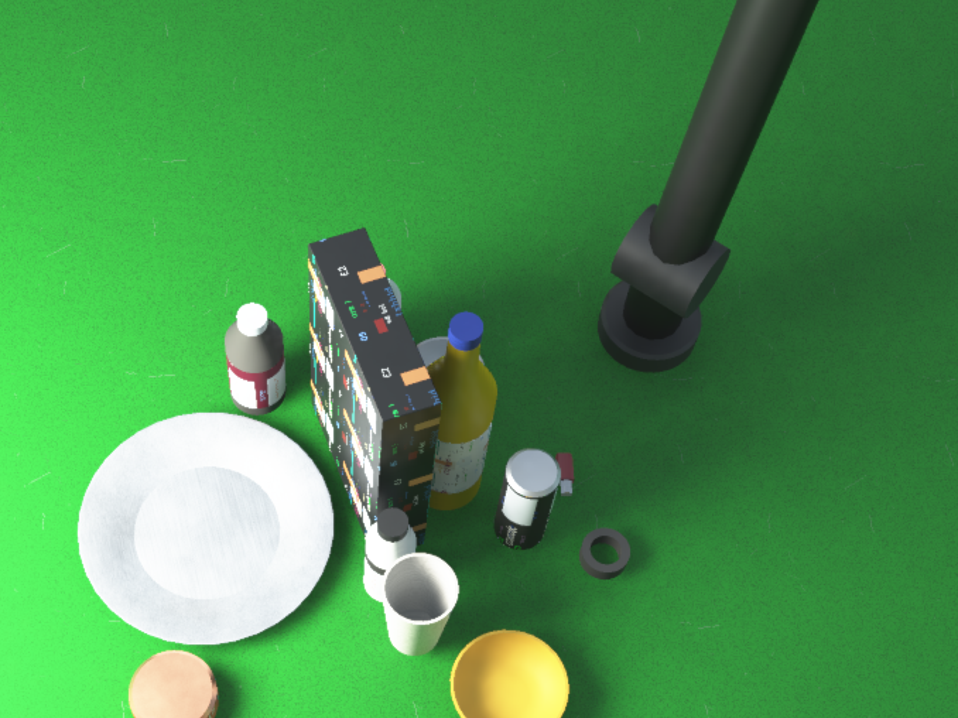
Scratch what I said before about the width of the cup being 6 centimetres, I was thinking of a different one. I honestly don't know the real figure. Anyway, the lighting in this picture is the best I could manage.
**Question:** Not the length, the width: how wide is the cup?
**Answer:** 7 centimetres

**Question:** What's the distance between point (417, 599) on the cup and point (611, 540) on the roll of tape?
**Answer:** 21 centimetres

